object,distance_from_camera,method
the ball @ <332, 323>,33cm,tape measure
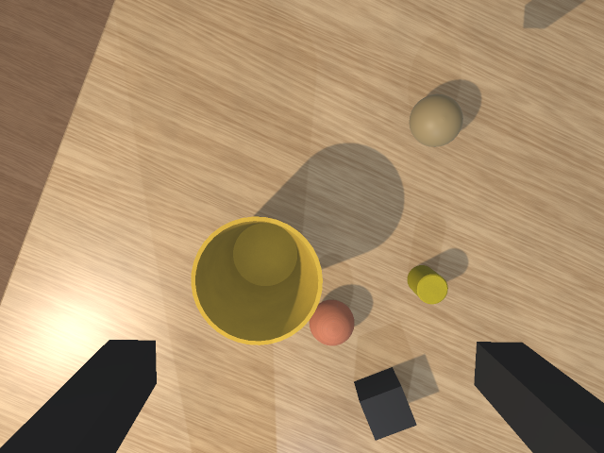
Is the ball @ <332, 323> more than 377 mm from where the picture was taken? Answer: Nope
